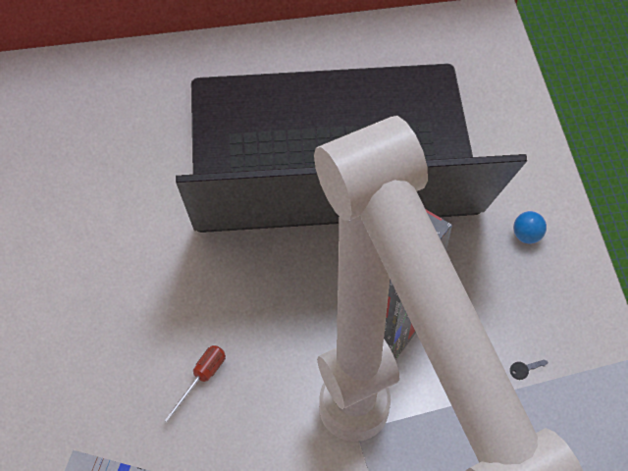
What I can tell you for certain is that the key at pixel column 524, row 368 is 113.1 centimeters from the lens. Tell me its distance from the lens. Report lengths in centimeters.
113.1 centimeters.
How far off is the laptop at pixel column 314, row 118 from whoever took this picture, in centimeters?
131.1 centimeters.
